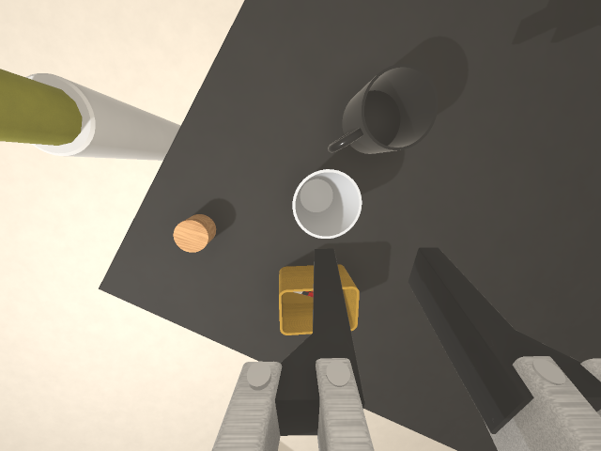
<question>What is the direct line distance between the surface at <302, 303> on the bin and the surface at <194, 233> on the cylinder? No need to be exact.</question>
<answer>20 centimeters.</answer>
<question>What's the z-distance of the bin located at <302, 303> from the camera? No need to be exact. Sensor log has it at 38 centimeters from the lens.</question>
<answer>38 centimeters.</answer>
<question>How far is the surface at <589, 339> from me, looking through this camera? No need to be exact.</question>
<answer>45 centimeters.</answer>
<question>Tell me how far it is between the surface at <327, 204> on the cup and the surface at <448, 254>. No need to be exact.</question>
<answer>22 centimeters.</answer>
